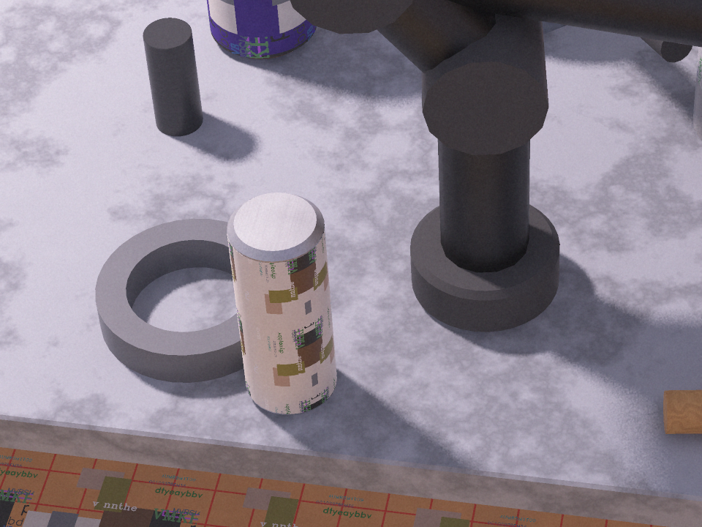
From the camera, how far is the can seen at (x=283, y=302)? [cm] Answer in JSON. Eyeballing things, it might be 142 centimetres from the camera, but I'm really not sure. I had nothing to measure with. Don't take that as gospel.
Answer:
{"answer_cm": 121}
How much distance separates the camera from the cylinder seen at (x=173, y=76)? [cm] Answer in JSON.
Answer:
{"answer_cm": 142}
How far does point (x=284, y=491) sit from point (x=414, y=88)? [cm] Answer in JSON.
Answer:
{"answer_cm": 68}
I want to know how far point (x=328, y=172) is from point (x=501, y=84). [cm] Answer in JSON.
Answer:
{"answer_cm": 26}
